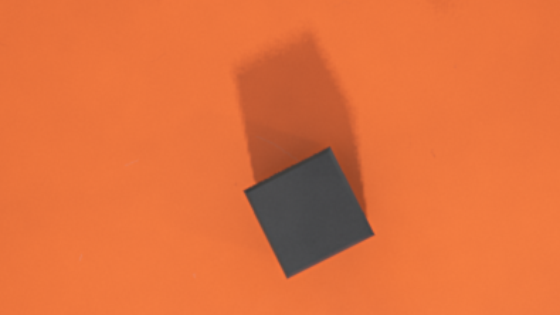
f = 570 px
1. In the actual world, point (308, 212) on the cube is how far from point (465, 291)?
Straight-line distance, point (308, 212) on the cube to point (465, 291): 7 centimetres.
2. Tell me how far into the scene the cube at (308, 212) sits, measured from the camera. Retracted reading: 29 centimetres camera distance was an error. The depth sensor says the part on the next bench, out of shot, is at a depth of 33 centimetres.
Along the camera's viewing axis, the cube at (308, 212) is 18 centimetres out.
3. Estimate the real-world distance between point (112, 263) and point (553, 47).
The distance from point (112, 263) to point (553, 47) is 18 centimetres.
